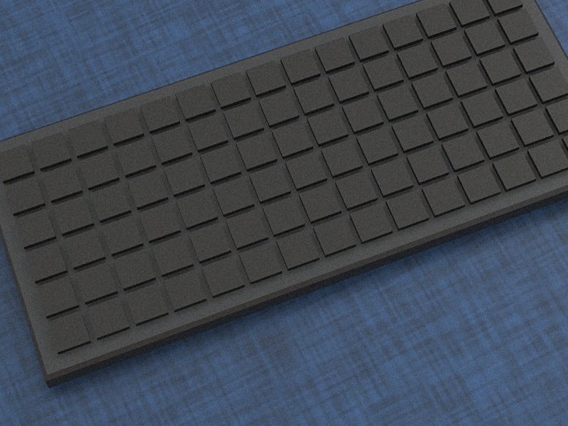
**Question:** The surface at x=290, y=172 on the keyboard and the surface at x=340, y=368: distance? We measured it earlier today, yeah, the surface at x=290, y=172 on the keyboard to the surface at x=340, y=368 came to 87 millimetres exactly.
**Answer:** It comes to 87 millimetres.

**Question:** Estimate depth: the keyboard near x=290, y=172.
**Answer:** That's 569 millimetres.

